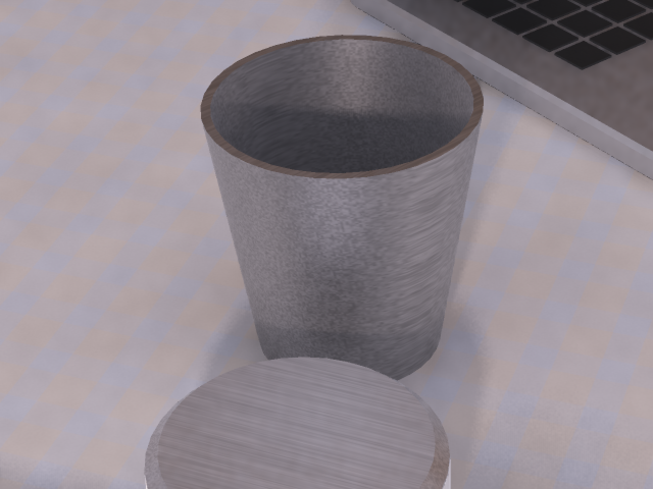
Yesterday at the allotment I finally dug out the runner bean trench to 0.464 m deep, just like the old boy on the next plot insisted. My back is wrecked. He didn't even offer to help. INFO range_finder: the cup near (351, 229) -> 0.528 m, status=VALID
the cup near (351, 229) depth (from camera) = 0.528 m
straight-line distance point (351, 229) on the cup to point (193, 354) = 0.092 m
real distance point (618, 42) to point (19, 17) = 0.261 m
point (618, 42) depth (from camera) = 0.729 m
